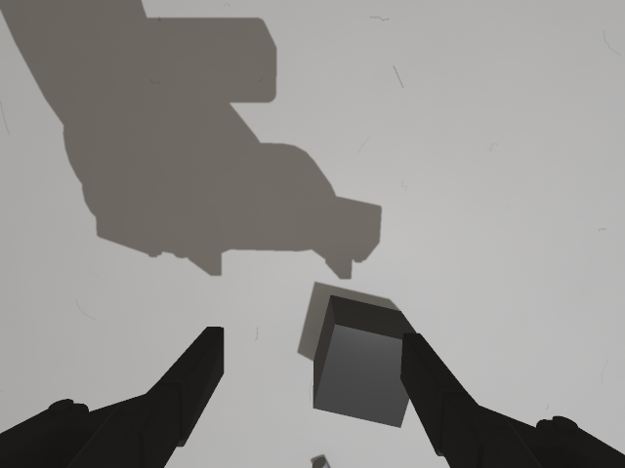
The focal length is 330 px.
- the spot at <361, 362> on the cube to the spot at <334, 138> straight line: 128 mm
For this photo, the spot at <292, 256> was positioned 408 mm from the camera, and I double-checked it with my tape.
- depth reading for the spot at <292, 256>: 408 mm
